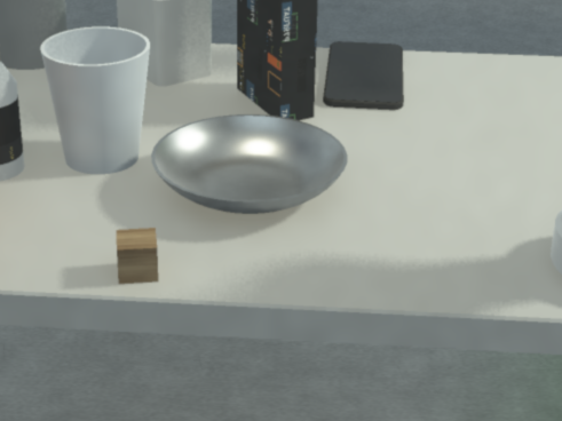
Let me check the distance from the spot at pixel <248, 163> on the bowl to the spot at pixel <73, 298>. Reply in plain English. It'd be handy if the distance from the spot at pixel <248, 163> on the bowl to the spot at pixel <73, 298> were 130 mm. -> approx 235 mm
